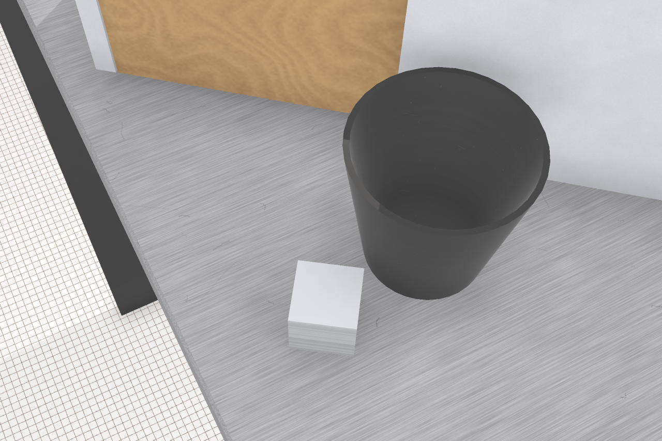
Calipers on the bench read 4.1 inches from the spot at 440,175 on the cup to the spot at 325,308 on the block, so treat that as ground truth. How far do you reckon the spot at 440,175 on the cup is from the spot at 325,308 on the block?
4.1 inches

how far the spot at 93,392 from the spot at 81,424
2.1 inches

